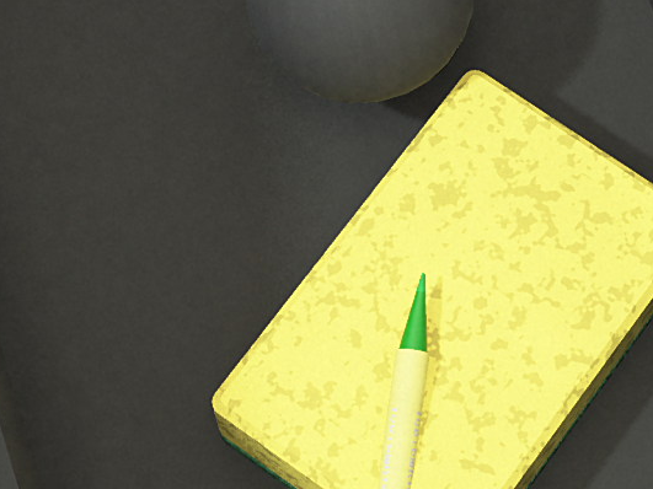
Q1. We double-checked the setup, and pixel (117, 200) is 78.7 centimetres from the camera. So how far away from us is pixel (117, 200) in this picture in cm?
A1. 78.7 centimetres.

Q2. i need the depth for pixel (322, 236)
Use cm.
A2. 78.1 centimetres.

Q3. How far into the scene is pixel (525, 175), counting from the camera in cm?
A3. 74.3 centimetres.

